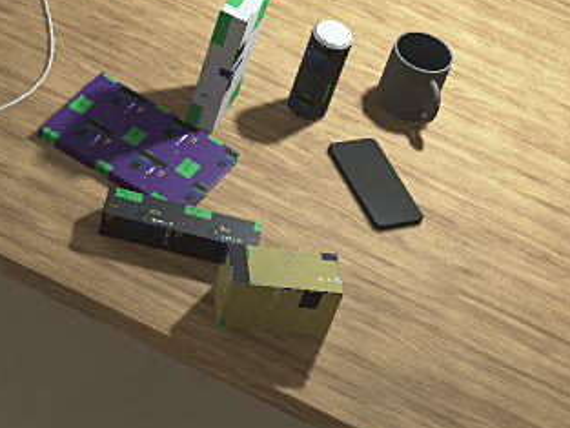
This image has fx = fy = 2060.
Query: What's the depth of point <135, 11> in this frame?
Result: 2.73 metres
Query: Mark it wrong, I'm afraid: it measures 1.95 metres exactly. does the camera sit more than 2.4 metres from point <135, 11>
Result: nope
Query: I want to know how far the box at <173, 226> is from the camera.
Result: 1.73 metres
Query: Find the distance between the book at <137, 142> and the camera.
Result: 1.81 metres
